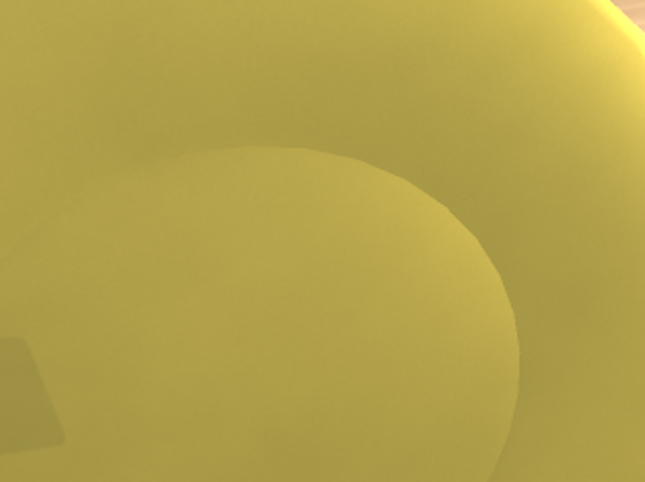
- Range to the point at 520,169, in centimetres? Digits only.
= 15
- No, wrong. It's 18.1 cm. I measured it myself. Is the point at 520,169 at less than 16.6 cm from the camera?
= no
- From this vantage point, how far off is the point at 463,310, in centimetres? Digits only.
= 20.1
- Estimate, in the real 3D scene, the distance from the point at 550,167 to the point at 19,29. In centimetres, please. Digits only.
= 12.2
